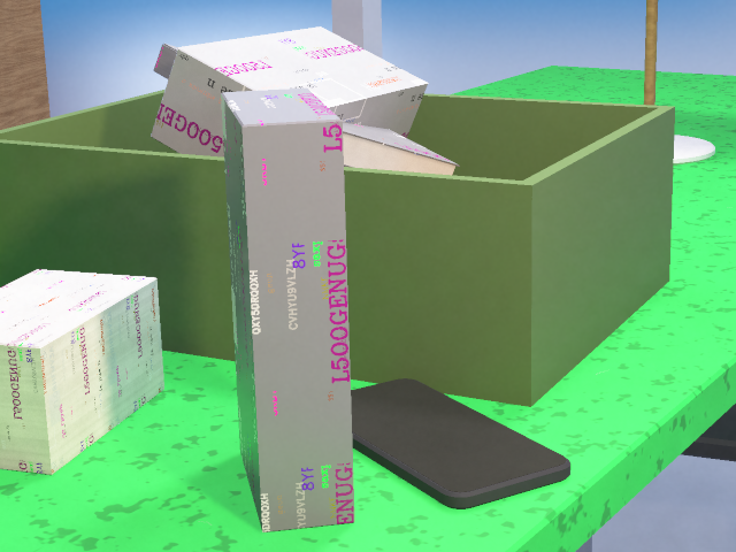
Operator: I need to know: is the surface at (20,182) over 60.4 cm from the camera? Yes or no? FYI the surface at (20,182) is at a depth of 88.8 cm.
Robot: yes
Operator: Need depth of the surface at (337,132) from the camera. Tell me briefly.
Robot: Along the camera's viewing axis, the surface at (337,132) is 58.5 cm out.
